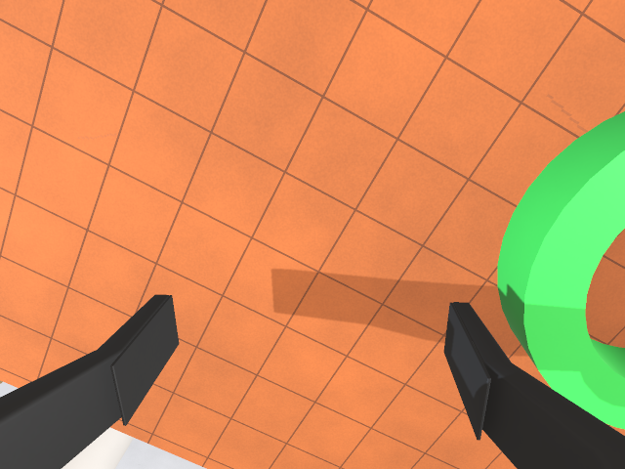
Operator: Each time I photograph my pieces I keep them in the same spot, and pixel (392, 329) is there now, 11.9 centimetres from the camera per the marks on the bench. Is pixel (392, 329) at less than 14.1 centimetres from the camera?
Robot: Yes.
